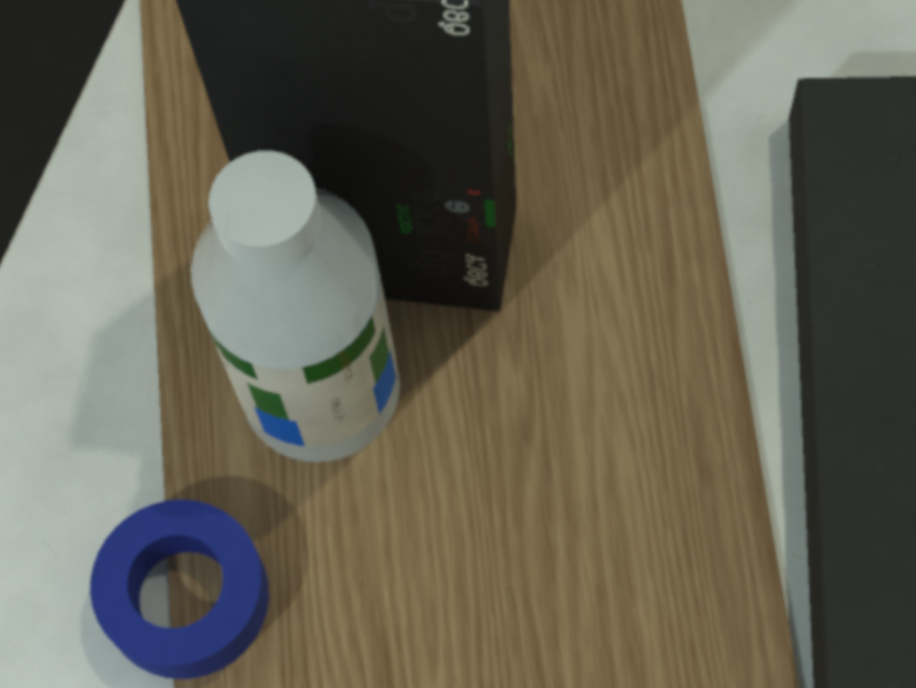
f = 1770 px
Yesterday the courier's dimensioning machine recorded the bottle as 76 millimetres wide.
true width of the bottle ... 76 millimetres.
